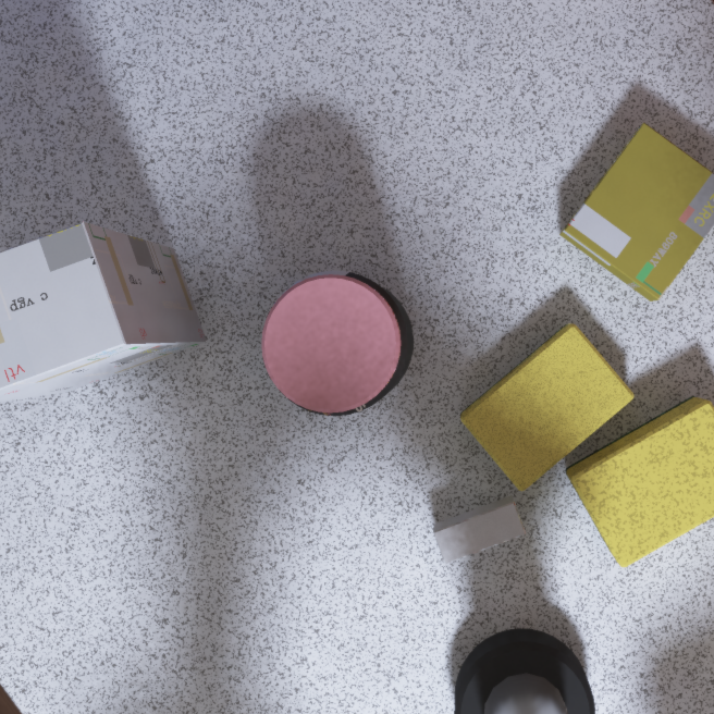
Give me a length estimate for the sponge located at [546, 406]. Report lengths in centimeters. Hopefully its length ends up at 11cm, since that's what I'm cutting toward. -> ~9.3cm
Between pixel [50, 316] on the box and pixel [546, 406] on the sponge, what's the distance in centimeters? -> ~29.3cm
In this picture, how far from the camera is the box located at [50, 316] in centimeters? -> ~48.8cm
